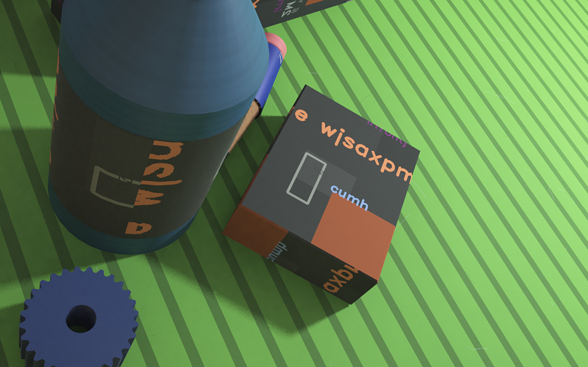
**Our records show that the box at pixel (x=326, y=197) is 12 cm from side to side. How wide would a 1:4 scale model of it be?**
Going by the figure you gave, it's 3 cm.

